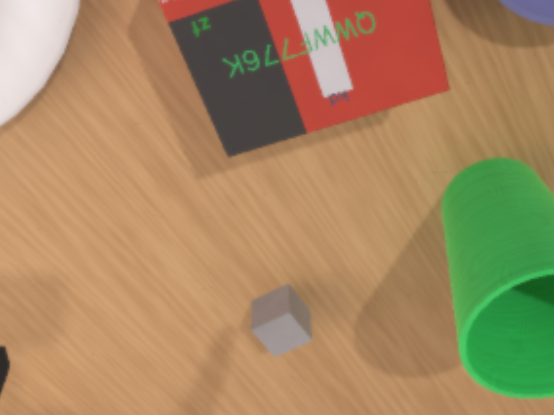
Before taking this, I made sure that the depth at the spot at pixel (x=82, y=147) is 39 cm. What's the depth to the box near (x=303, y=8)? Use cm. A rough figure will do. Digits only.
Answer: 29
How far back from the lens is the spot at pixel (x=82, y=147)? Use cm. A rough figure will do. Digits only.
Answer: 39
